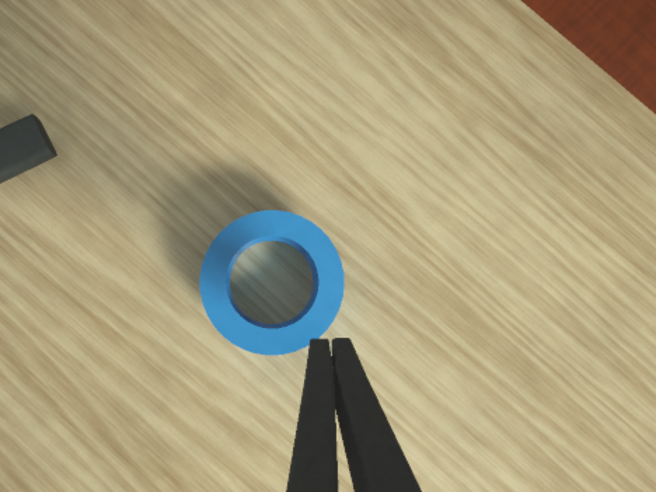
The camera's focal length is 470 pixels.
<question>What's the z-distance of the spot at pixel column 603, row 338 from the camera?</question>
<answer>I'd estimate 19.6 centimeters.</answer>
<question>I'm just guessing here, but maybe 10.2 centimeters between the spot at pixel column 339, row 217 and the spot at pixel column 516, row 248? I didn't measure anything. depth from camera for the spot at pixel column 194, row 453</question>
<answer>Maybe 17.1 centimeters.</answer>
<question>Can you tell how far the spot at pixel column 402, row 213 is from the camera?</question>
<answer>The depth is 19 centimeters.</answer>
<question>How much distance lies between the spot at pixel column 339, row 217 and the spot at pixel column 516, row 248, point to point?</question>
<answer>approx 7.1 centimeters</answer>
